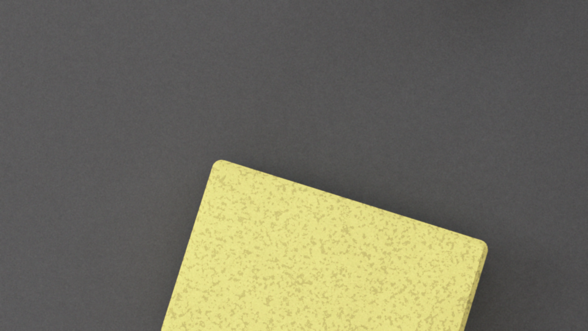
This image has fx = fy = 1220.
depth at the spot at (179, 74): 44 cm
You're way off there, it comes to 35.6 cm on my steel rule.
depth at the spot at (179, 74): 35.6 cm
